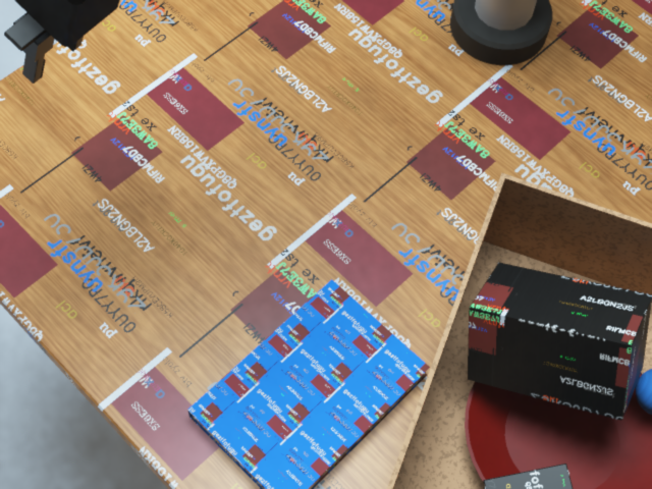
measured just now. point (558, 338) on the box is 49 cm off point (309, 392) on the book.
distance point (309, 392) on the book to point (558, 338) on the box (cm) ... 49
